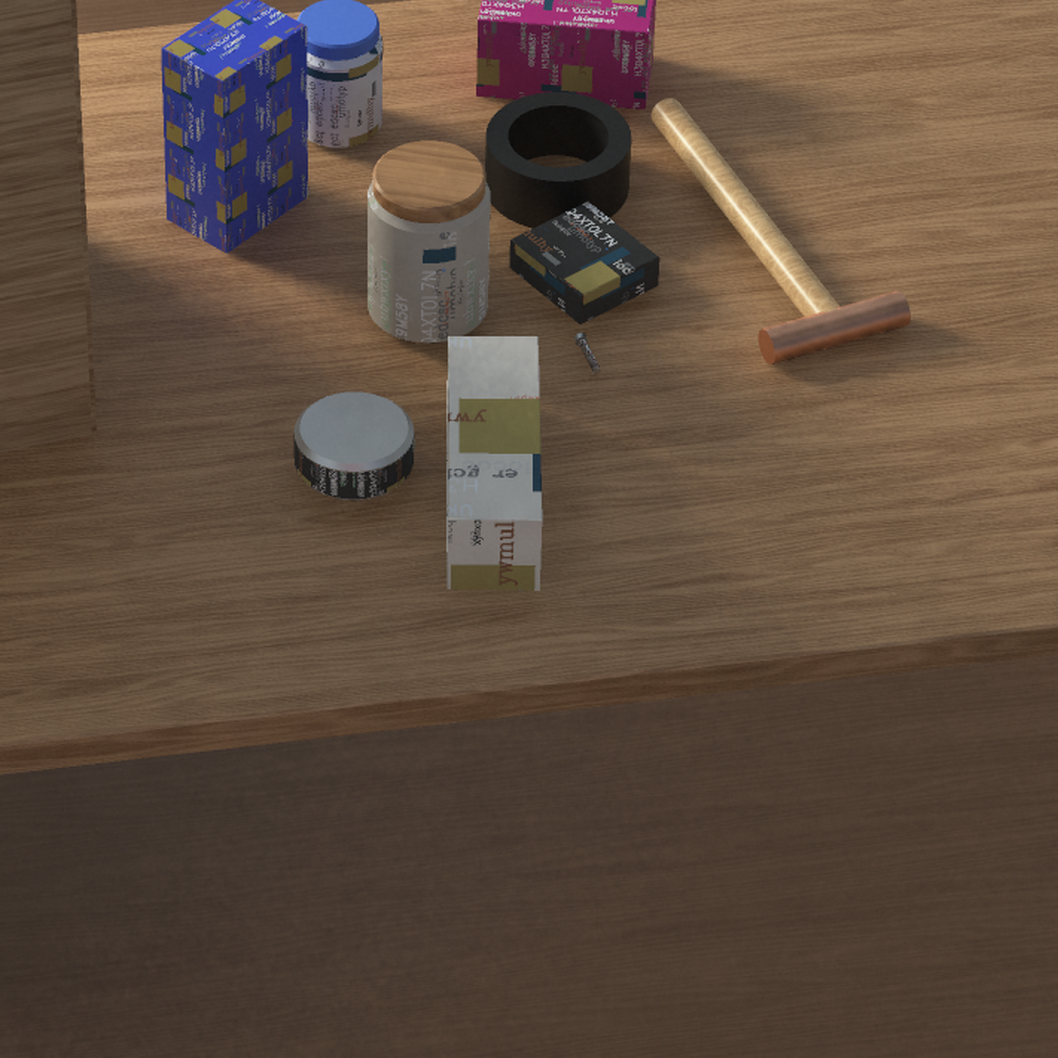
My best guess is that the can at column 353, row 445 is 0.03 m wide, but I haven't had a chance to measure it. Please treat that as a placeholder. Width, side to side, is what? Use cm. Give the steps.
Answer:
Distance: about 340.2 cm
Edge pixels: (295, 445), (412, 445)
Span in pixels = 412 - 295 = 117 px
Focal length: about 4820 px
Real span = distance * span in pixels / focal length = 340.2 * 117 / 4820 = 8.3 cm
